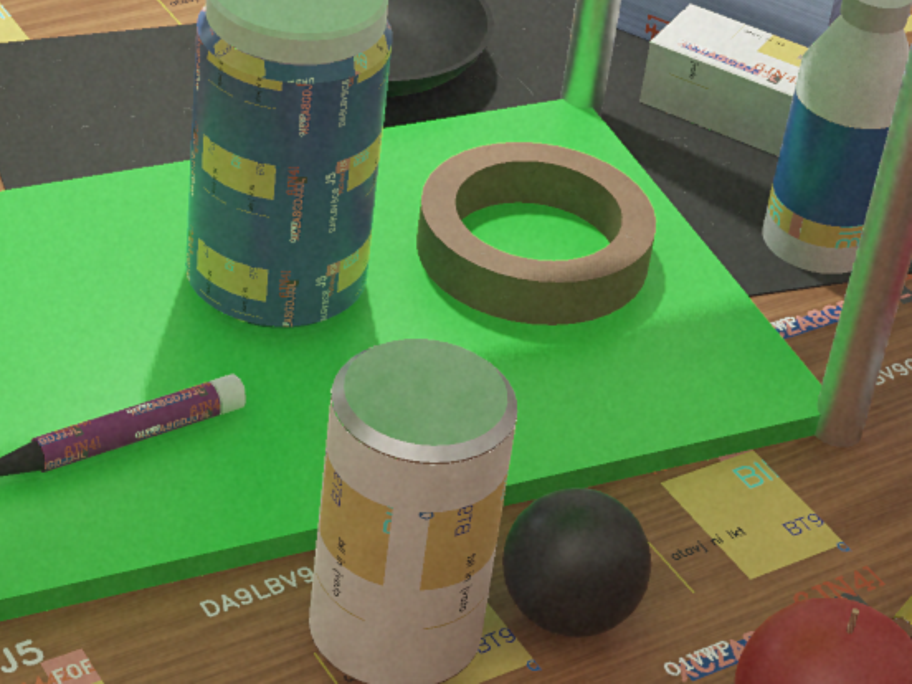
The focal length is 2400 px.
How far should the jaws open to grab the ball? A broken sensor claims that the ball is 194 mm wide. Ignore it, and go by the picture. Around 55 mm, I'd say.
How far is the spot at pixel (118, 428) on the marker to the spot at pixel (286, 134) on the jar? approx 136 mm
